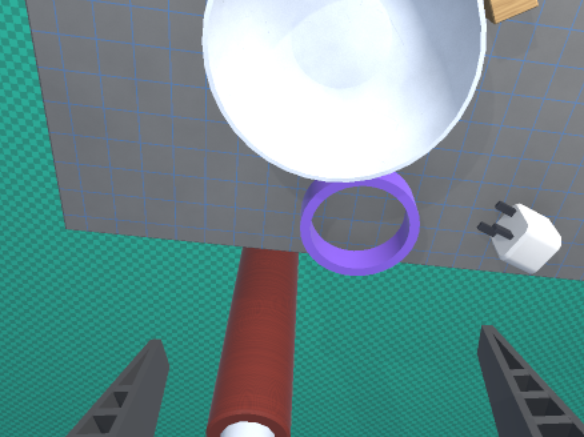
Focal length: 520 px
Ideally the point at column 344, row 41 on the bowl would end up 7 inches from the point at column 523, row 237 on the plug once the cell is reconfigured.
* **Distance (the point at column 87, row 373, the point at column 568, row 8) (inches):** 65
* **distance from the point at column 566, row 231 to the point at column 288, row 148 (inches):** 10
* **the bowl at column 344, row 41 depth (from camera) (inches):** 13
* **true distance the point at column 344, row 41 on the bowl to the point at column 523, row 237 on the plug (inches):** 8
